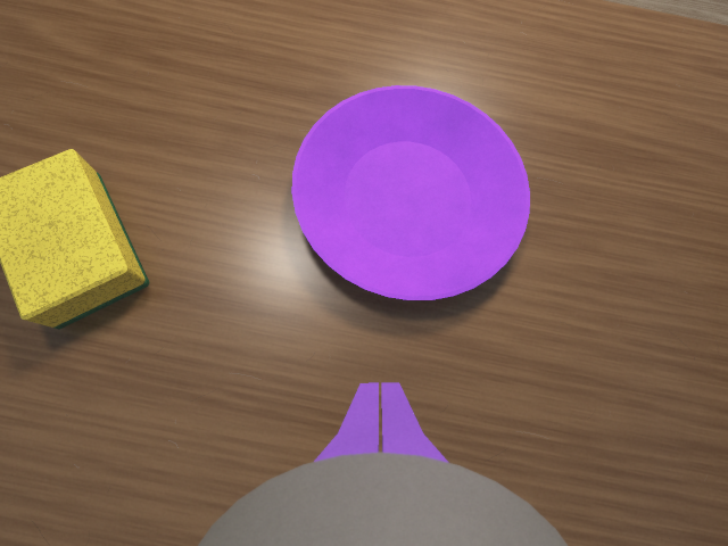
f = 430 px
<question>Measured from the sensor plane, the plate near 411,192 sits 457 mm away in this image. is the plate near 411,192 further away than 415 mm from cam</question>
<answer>yes</answer>
